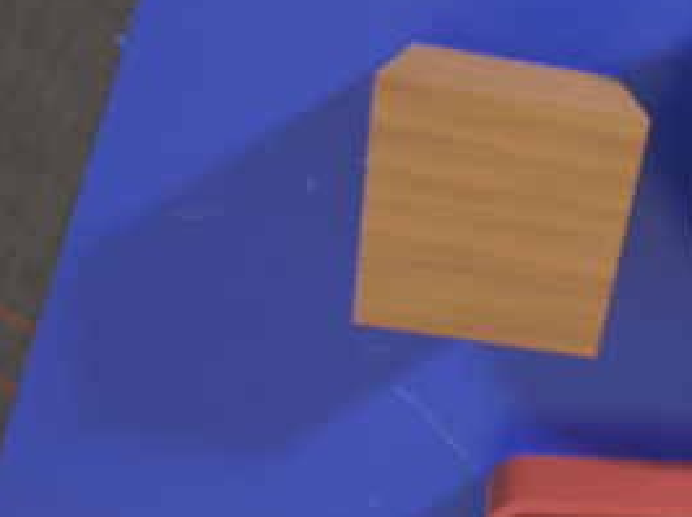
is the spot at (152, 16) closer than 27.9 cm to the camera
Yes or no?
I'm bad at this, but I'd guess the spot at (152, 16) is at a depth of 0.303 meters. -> Yes.
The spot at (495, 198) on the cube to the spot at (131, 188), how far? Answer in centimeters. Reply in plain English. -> Going straight from the spot at (495, 198) on the cube to the spot at (131, 188) covers 11.4 cm.
